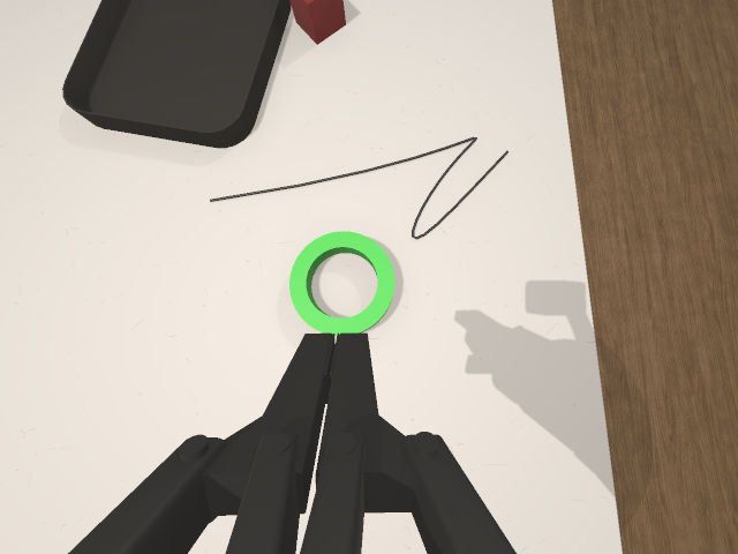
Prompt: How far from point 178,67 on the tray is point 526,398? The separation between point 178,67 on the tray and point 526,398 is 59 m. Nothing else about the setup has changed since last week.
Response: 59 m can't be right. It looks like about 59.4 centimetres.

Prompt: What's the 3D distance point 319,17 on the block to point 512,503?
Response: 58.8 centimetres

